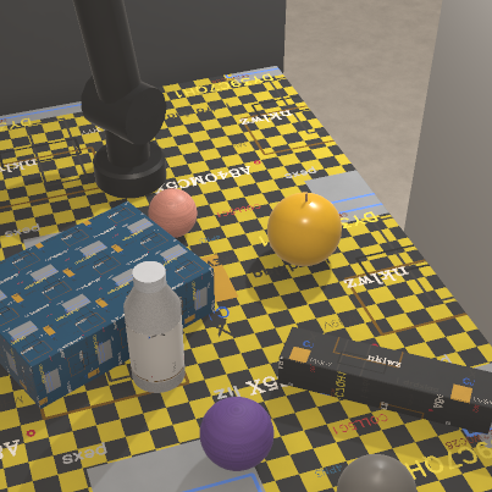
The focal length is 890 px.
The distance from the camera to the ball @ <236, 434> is 76.5 cm.
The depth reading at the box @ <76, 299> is 88.8 cm.
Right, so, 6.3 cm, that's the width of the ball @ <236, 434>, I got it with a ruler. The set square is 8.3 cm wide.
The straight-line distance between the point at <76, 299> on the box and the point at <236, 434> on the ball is 23.4 cm.
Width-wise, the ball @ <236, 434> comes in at 6.3 cm.
